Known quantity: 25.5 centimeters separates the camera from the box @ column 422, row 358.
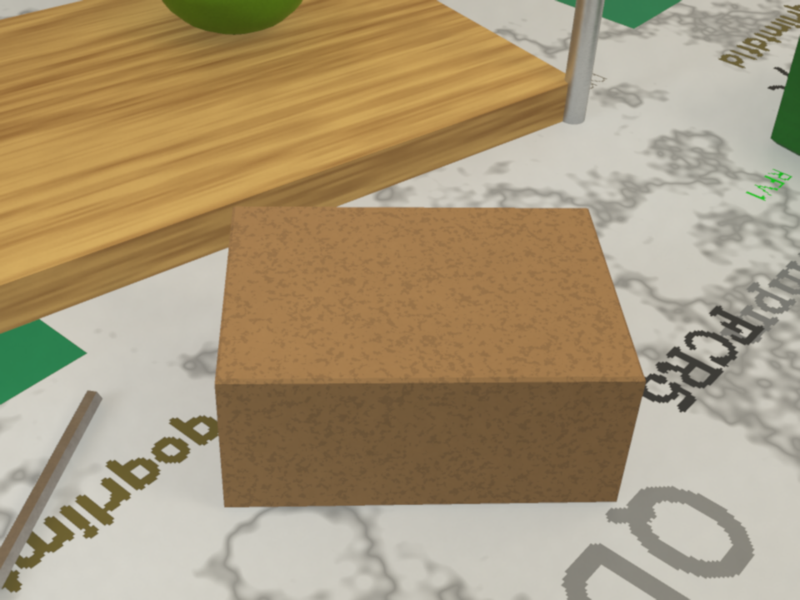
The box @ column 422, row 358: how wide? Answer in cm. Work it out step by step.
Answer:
Distance = 25.5 cm (from the question)
Opposite edges: (217, 357), (637, 357)
Apparent size = 637 − 217 = 420 px
Focal length ≈ 1130 px
Real size = distance × apparent size ÷ focal length = 25.5 × 420 ÷ 1130 = 9.5 cm
